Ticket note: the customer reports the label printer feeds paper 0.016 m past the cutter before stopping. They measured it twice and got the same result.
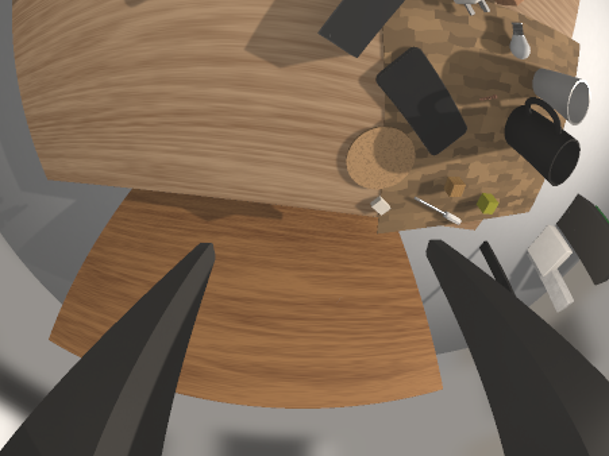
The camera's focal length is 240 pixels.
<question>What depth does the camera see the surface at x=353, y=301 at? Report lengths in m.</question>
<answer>About 0.575 m</answer>
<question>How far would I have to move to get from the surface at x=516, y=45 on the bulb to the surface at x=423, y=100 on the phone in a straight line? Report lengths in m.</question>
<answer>About 0.164 m</answer>
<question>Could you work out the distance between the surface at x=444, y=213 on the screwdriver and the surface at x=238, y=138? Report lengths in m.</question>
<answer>About 0.353 m</answer>
